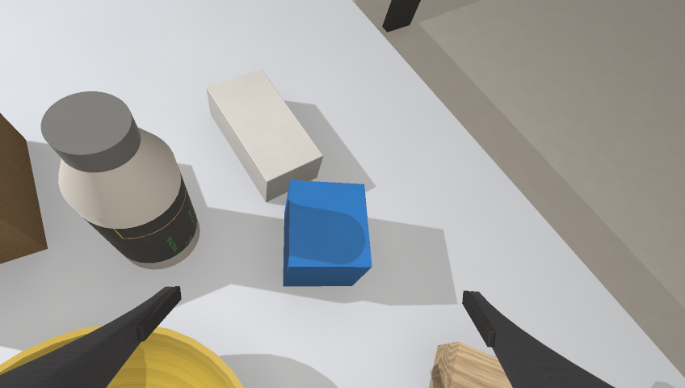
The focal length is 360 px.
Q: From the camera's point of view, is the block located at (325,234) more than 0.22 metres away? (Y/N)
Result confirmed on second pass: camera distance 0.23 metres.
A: Y
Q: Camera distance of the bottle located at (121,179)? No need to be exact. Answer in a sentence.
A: The camera is 0.16 metres from the bottle located at (121,179).
